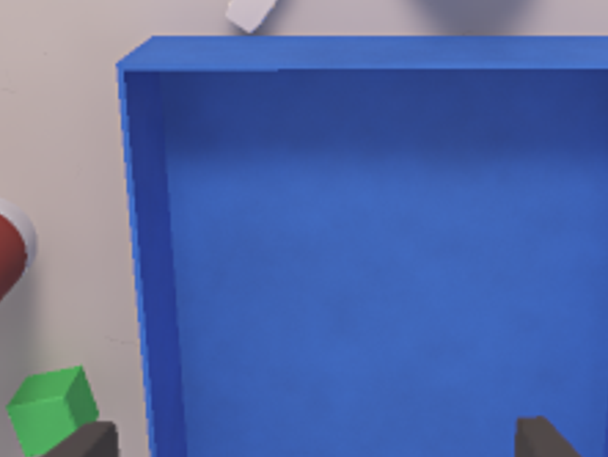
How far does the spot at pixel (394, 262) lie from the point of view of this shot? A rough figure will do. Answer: 44 cm
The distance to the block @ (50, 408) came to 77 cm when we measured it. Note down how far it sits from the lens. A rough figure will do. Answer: 77 cm
